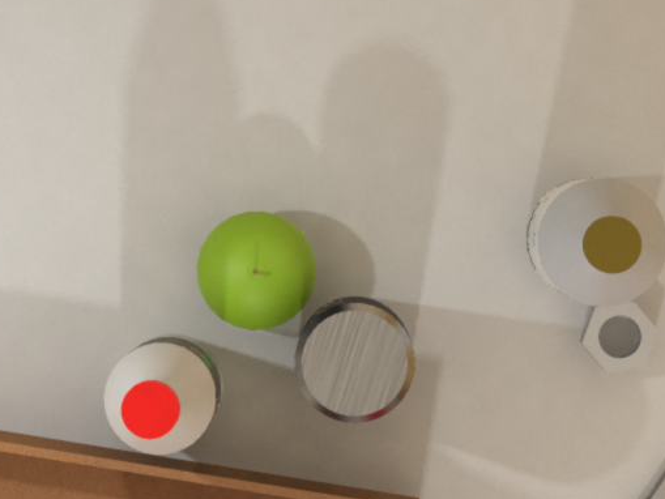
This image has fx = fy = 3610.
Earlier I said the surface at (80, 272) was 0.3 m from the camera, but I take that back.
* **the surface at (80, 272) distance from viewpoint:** 2.1 m
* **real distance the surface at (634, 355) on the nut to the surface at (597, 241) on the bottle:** 0.2 m
